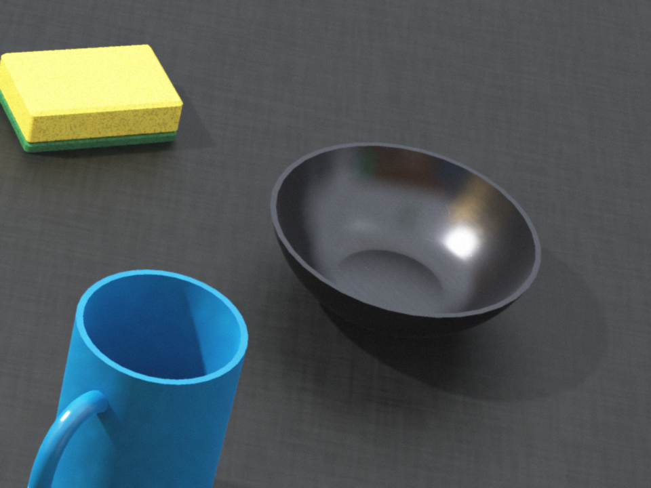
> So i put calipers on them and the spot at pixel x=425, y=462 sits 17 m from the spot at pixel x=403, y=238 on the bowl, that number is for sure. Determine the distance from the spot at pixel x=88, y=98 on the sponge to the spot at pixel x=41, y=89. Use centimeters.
about 2.6 cm
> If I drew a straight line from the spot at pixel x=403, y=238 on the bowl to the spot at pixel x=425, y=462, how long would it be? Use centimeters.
About 16.9 cm, going by the photo. Is 17 m a typo?
